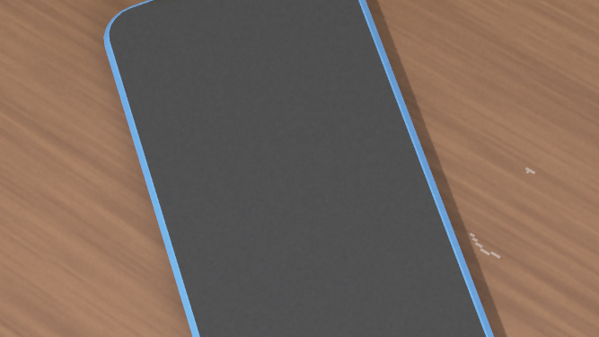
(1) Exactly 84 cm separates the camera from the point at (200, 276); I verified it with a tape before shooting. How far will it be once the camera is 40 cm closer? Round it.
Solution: 44 cm
